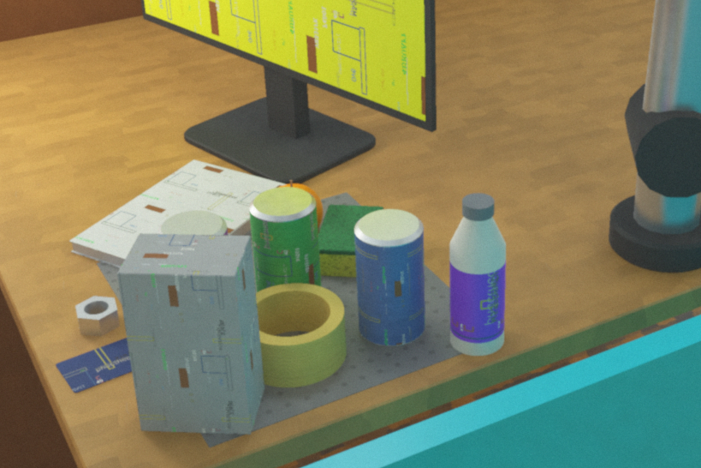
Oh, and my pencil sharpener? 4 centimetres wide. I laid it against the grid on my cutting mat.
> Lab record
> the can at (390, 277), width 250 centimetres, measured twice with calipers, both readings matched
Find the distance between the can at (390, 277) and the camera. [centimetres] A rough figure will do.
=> 111 centimetres
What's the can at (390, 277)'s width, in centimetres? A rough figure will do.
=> Roughly 6 centimetres. The 250 centimetres figure must have the wrong number or unit.
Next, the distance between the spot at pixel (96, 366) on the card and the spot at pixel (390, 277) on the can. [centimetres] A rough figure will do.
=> 30 centimetres
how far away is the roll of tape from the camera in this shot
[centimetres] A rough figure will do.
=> 108 centimetres
